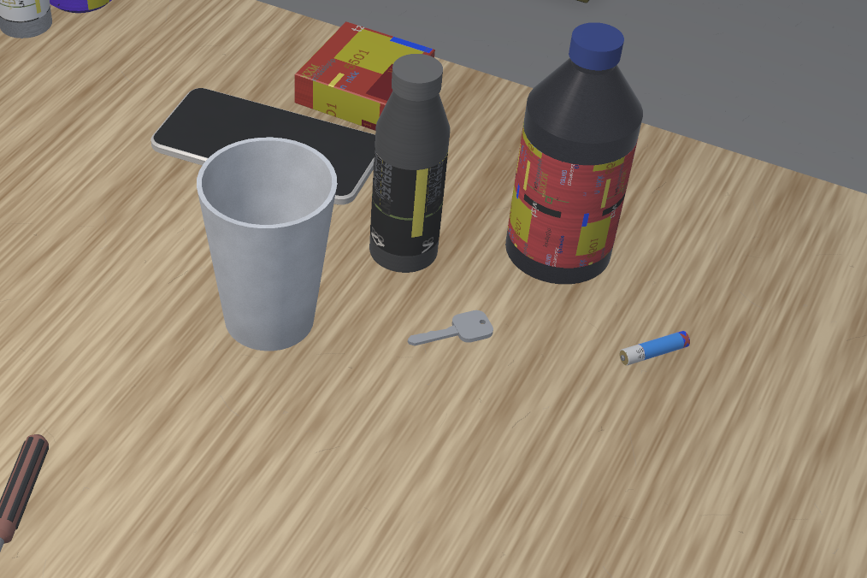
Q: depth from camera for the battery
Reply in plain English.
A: The camera is 0.83 m from the battery.
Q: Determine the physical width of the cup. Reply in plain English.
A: The cup: about 0.07 m.
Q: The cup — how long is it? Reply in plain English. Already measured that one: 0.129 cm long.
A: 0.129 cm can't be right. It looks like about 0.129 m.
